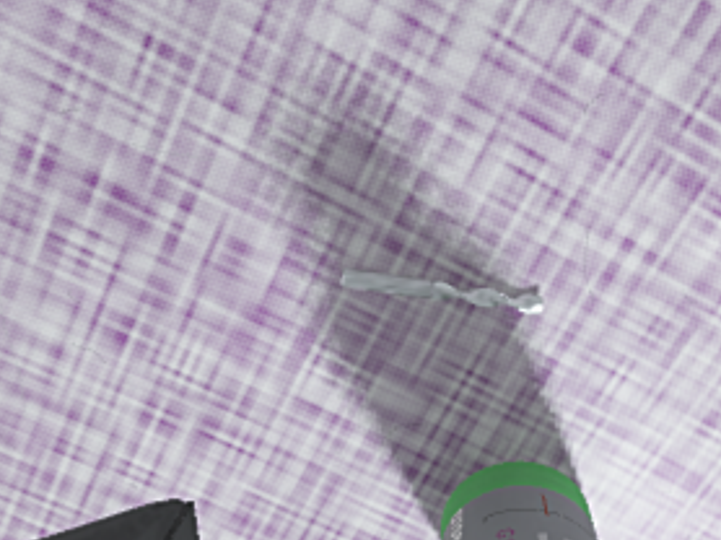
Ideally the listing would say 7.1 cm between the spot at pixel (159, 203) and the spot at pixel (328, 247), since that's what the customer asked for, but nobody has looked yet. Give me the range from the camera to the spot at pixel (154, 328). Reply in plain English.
I'd estimate 25.9 cm.
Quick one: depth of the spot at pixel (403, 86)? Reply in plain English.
About 23 cm.
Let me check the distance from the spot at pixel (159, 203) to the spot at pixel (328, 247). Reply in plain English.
That's roughly 4.8 cm.
